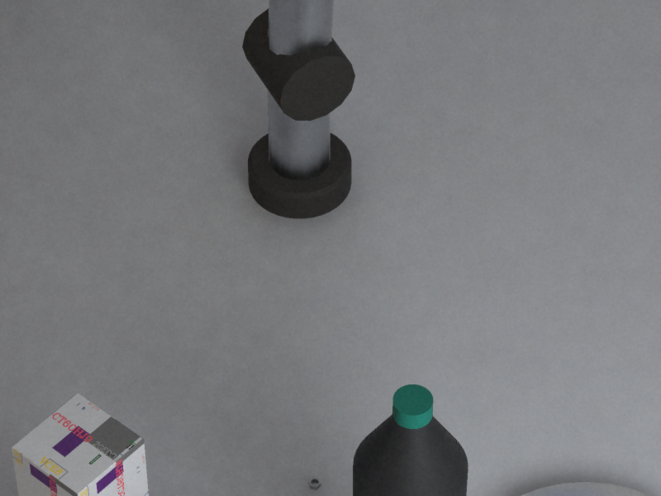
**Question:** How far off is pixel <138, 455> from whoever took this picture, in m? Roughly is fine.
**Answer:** roughly 2 m

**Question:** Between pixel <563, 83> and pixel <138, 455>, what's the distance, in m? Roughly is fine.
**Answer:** roughly 0.8 m

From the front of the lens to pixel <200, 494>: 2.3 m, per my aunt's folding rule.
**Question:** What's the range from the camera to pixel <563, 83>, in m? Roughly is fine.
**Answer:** roughly 2.7 m

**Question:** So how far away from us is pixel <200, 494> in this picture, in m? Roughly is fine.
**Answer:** 2.3 m

